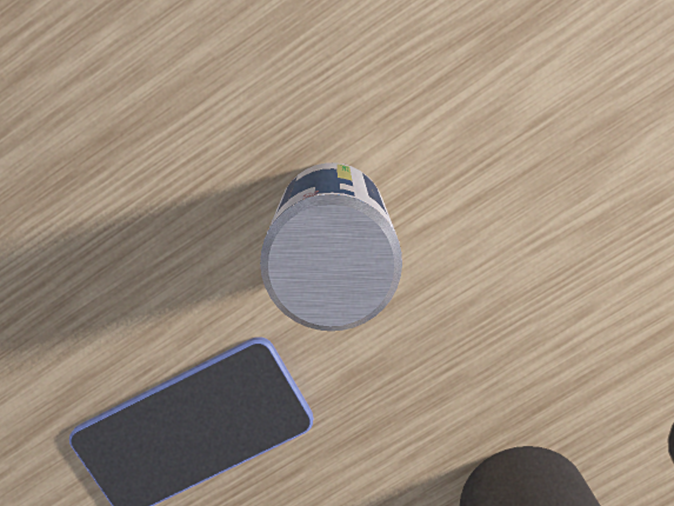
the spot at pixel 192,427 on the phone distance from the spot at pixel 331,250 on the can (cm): 21.2
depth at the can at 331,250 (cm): 31.2
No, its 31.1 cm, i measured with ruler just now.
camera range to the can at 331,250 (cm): 31.1
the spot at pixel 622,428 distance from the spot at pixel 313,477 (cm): 21.5
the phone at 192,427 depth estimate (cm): 45.9
